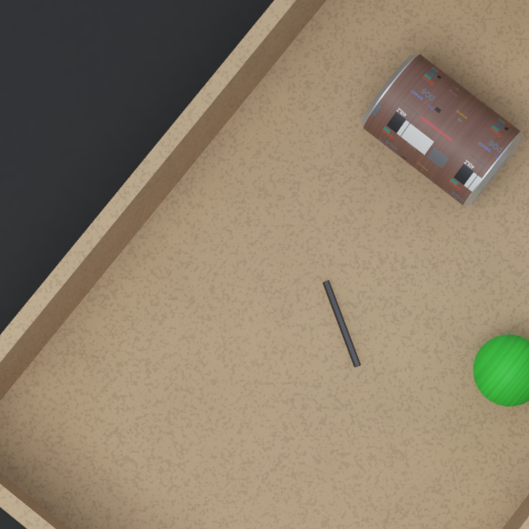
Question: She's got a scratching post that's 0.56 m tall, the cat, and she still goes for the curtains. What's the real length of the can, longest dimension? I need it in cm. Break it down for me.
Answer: Depth ~ 152.2 cm
Opposite edges: (383, 85), (497, 172)
Apparent span = sqrt((497 - 383)**2 + (172 - 85)**2) = 143 px
Focal length ~ 1960 px
Real span = depth * apparent span / focal length = 152.2 * 143 / 1960 = 11.1 cm
